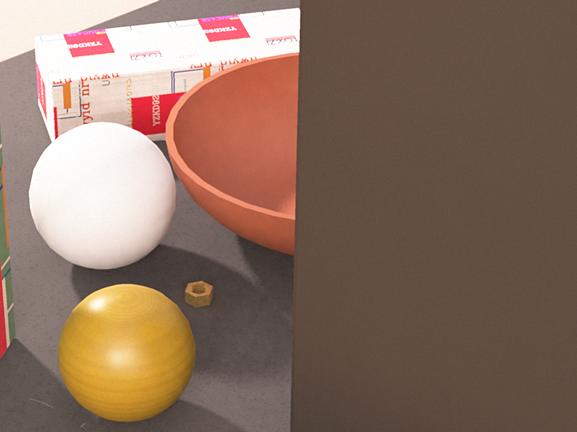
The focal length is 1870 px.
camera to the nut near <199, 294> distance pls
It's roughly 27.8 in from the lens.
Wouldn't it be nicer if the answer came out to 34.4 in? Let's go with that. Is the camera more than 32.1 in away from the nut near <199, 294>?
no
